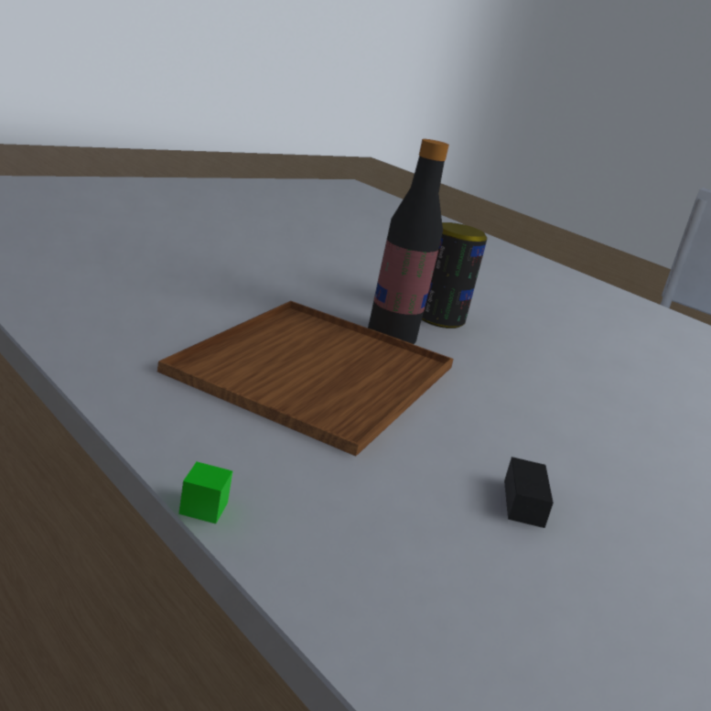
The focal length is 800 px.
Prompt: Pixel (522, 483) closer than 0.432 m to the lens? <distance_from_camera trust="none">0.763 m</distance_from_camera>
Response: No

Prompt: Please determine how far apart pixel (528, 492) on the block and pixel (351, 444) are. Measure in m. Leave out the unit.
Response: 0.149

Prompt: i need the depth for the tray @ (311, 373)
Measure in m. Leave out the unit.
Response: 0.803

